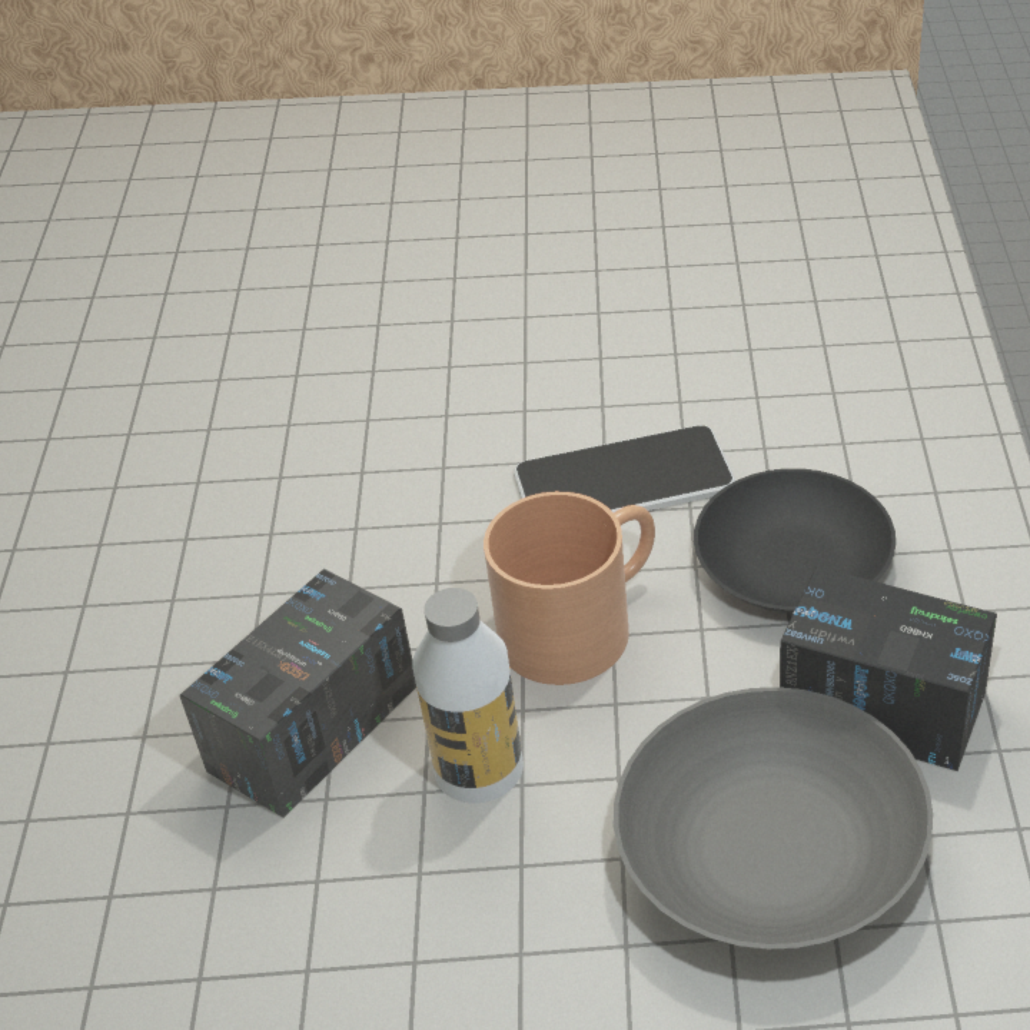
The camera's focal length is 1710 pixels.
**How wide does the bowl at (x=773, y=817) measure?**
0.185 m.

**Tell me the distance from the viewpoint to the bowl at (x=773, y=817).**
1.03 m.

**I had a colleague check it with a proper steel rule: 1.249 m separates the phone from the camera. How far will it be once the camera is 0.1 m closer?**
1.149 m.

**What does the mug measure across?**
0.091 m.

